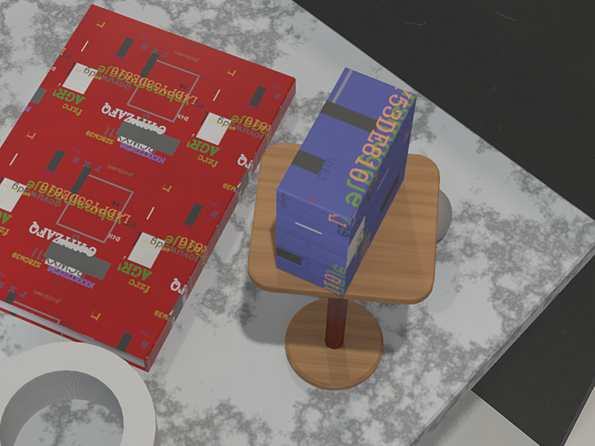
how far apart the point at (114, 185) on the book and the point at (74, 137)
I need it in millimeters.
50
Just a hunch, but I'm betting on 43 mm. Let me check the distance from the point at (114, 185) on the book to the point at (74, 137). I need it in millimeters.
50
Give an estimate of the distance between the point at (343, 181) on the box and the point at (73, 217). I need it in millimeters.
316
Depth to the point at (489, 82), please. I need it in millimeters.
1202
